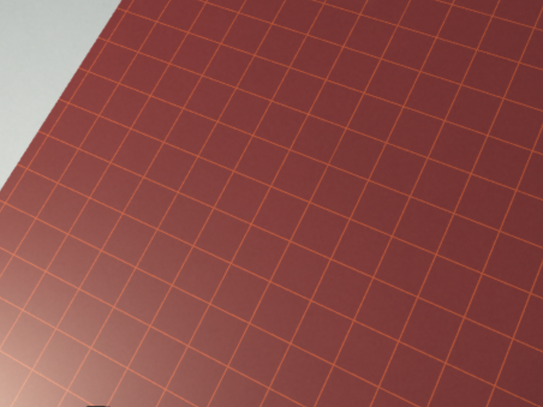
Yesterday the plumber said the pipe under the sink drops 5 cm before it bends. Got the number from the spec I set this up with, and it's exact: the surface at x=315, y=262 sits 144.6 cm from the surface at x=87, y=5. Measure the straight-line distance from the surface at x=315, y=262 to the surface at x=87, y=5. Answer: 144.6 cm
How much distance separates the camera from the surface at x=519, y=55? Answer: About 34 cm
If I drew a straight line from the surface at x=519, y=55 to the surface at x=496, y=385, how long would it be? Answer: About 18 cm
